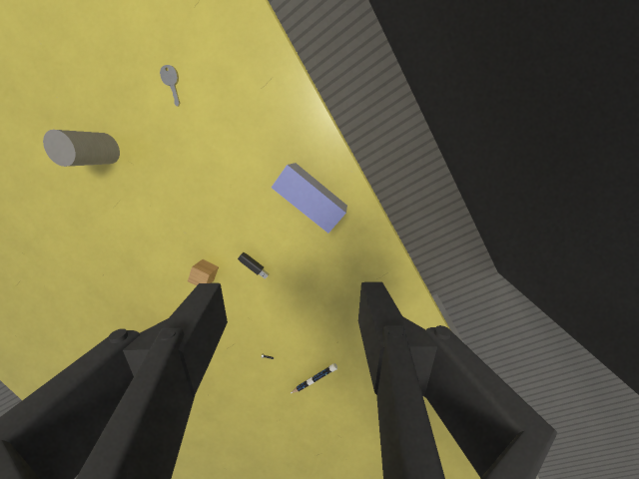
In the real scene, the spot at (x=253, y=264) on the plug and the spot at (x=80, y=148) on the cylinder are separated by 9.6in, point to point.
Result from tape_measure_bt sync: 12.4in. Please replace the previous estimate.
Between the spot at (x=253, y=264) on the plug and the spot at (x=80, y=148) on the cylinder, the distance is 12.4in.
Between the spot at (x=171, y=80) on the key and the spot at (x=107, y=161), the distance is 7.1in.
